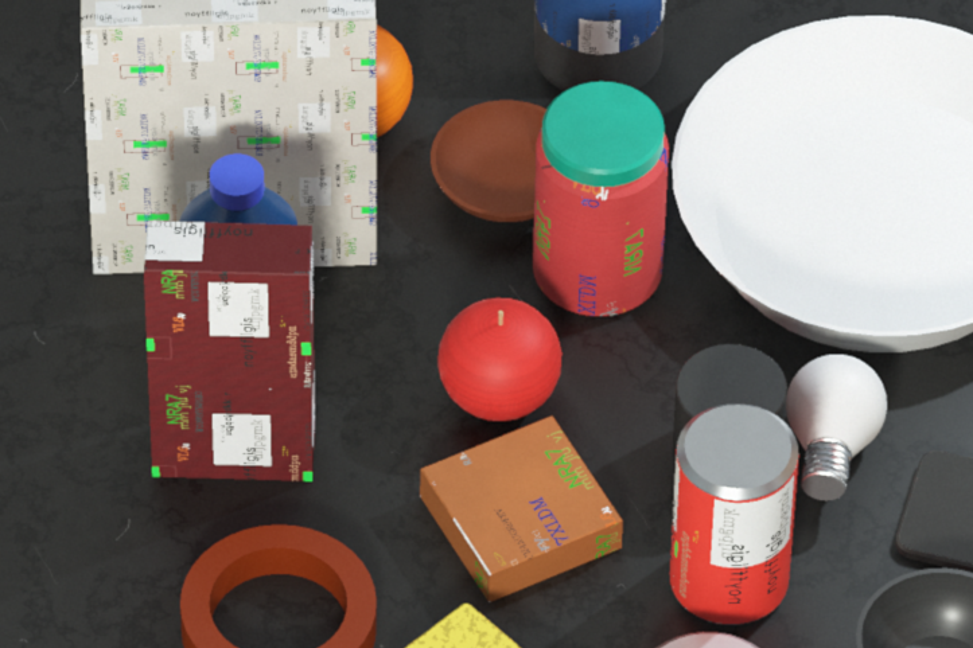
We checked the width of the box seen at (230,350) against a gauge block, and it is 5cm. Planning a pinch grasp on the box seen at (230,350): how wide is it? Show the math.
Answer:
Physical span = 5.0 cm (given)
There's nothing to calculate: the width is 5.0 cm.
